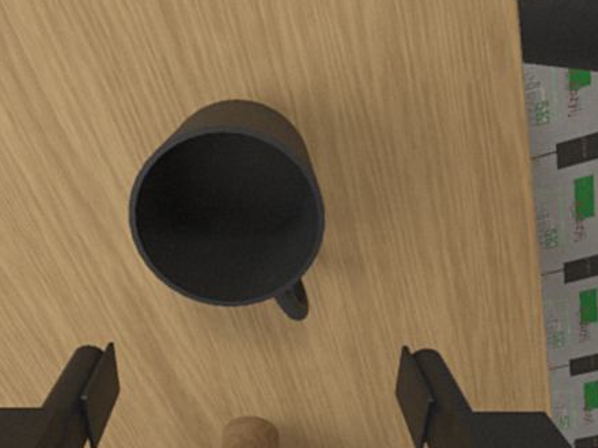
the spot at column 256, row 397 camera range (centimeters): 35.2
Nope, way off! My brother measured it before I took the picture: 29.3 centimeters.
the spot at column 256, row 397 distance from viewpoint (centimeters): 29.3
